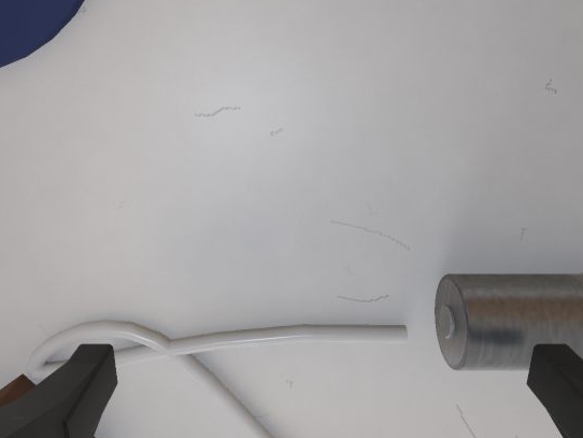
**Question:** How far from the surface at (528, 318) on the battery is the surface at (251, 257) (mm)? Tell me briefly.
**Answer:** Close to 75 mm.

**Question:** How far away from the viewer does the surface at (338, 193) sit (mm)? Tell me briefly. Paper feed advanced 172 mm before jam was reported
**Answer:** About 128 mm from the camera.

